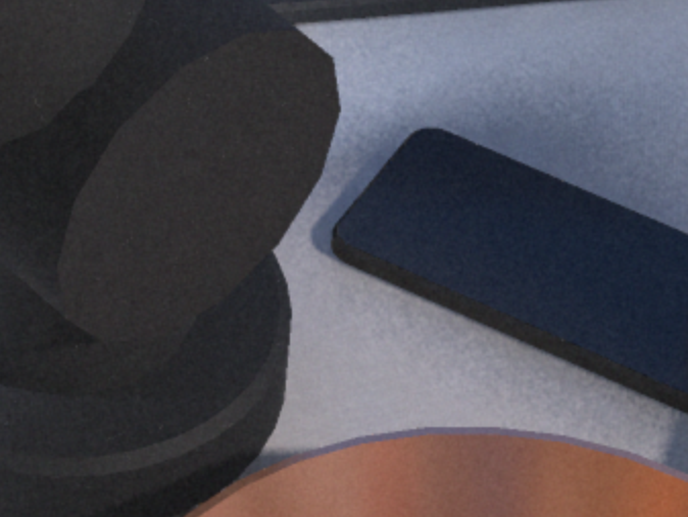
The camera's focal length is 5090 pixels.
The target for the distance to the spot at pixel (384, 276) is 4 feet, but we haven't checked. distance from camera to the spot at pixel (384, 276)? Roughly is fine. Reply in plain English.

Approximately 5 feet.

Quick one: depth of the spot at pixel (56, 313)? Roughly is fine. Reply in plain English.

I'd say 5 feet.

